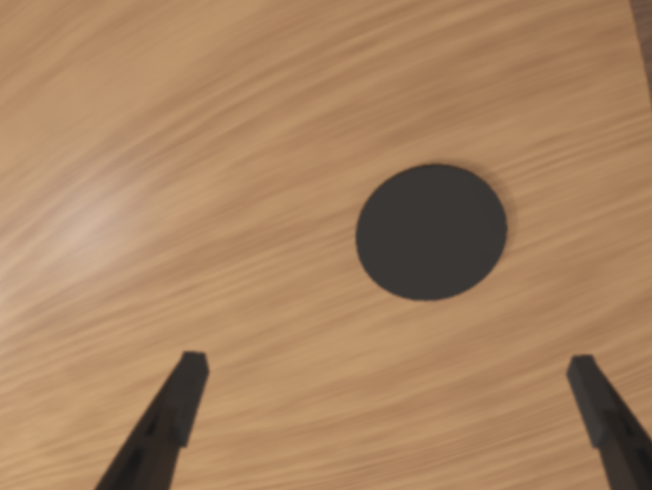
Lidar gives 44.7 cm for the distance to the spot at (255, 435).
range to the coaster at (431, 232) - 34 cm
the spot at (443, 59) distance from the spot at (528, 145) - 7.7 cm
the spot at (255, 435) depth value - 44.7 cm
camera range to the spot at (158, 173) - 32.8 cm
